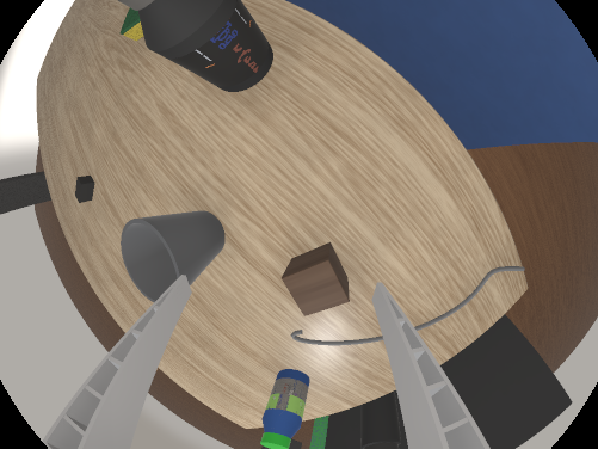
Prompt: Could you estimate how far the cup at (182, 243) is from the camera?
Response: 4.8 inches

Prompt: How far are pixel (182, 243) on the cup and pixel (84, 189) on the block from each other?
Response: 10.8 inches

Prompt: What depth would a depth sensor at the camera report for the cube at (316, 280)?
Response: 5.6 inches

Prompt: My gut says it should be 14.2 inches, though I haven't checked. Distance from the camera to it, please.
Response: 5.6 inches

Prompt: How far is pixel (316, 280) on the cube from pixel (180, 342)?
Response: 10.5 inches

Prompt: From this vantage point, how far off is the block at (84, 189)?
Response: 7.9 inches

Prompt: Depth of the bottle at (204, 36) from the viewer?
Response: 2.8 inches

